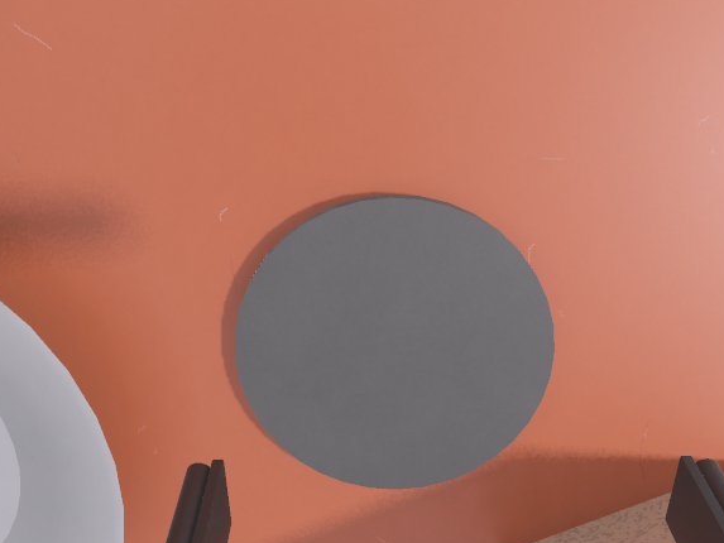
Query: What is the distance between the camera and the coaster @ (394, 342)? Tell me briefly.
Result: It's 19.9 cm away.
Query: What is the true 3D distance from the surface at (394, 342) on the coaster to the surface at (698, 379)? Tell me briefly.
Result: Approximately 8.4 cm.
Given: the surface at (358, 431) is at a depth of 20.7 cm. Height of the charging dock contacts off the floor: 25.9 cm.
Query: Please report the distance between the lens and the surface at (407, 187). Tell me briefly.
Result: That's 18.9 cm.
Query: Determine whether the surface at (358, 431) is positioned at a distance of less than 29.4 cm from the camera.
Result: yes
